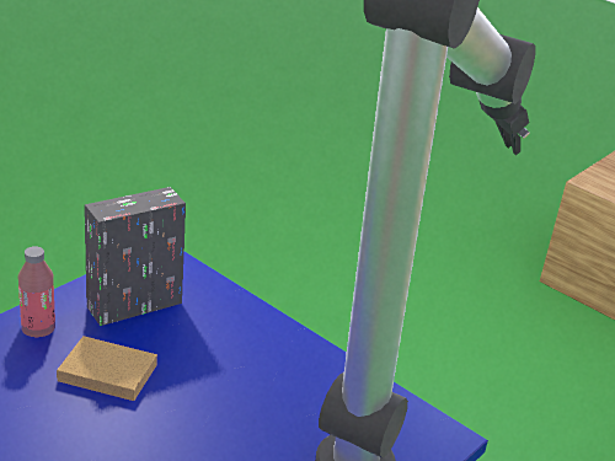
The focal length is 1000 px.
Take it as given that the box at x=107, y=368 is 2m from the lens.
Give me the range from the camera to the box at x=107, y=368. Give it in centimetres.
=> 200 centimetres
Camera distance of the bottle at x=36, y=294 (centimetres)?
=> approximately 204.8 centimetres
